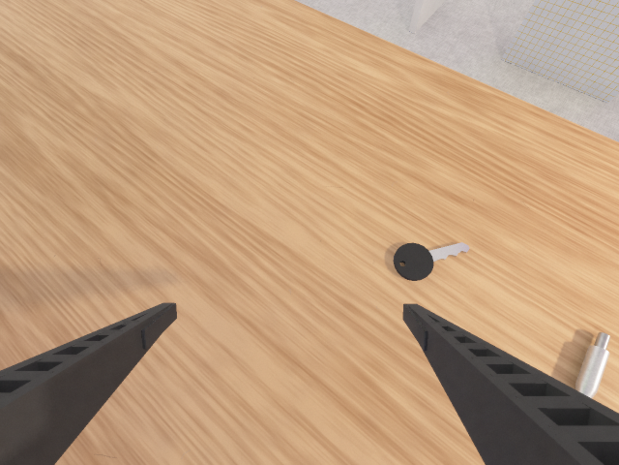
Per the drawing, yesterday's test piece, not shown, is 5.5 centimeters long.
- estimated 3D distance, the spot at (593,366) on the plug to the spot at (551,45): 166.4 centimeters.
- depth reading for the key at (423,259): 20.7 centimeters.
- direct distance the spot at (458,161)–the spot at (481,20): 186 centimeters.
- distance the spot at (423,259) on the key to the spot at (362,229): 4.6 centimeters.
